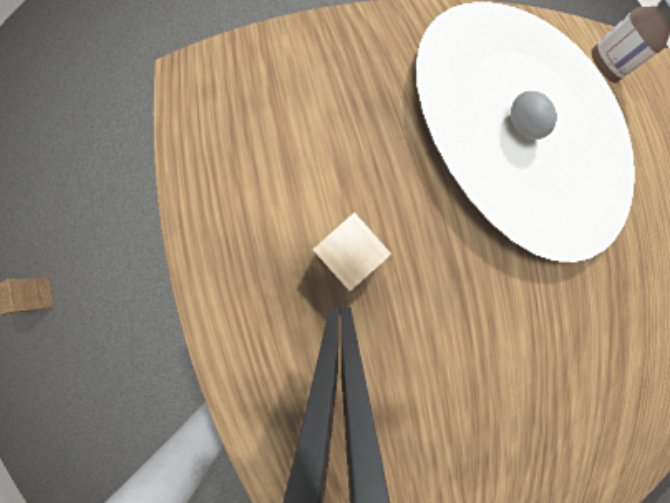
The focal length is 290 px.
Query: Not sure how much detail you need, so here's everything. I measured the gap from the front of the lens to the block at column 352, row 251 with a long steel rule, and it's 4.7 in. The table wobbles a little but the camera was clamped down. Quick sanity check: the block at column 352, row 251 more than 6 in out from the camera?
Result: Nope
